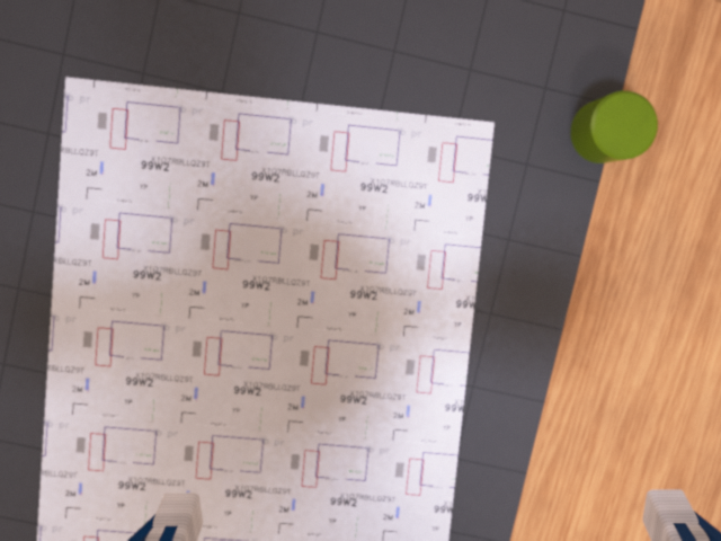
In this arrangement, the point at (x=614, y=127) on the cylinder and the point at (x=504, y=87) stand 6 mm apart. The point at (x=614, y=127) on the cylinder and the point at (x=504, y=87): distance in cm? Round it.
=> It looks closer to 6 centimeters, so I'd double-check that 6 mm.
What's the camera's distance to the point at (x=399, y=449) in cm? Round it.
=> roughly 38 centimeters
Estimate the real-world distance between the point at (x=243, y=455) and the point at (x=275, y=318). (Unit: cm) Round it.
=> roughly 7 centimeters
